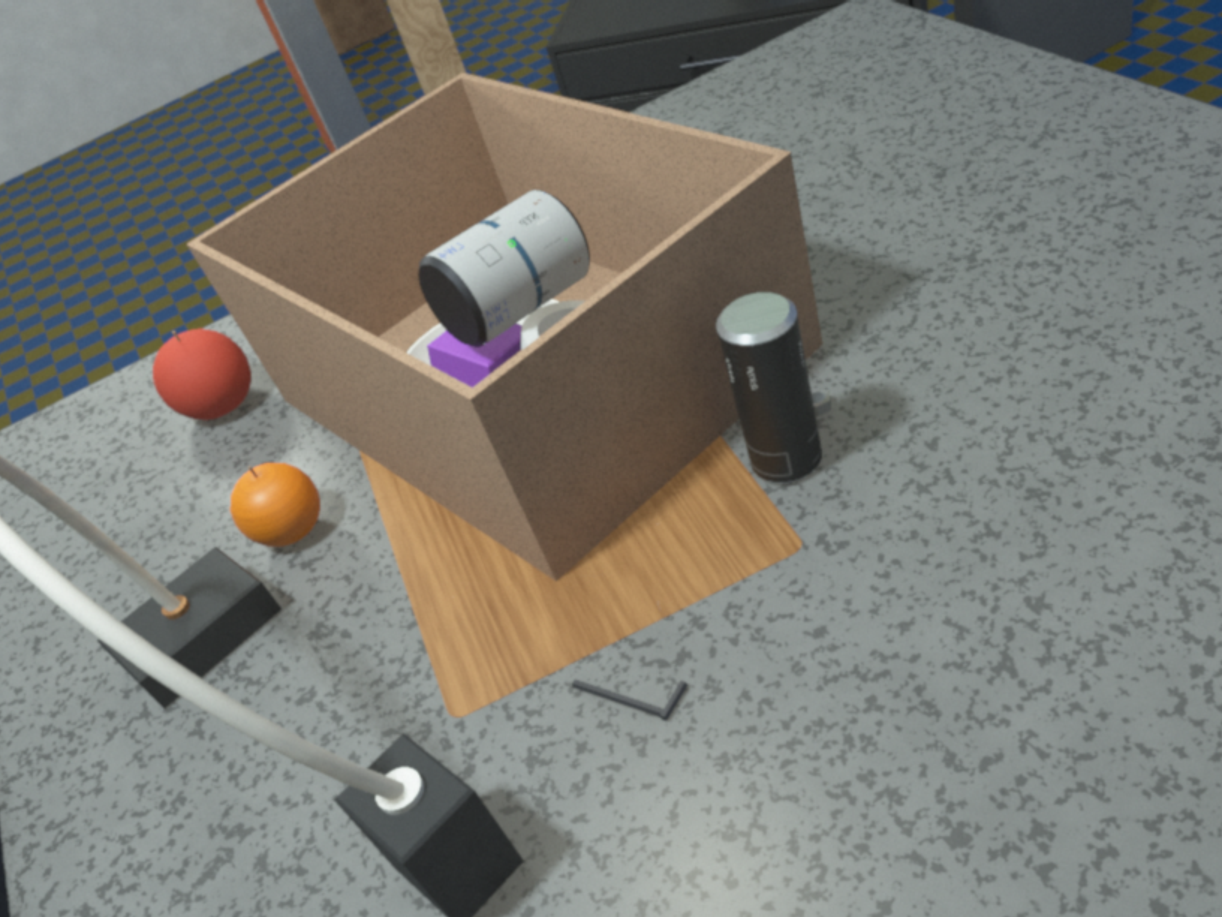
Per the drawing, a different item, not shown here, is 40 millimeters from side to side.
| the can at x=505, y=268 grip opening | 71 millimeters. |
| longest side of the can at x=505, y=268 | 125 millimeters. |
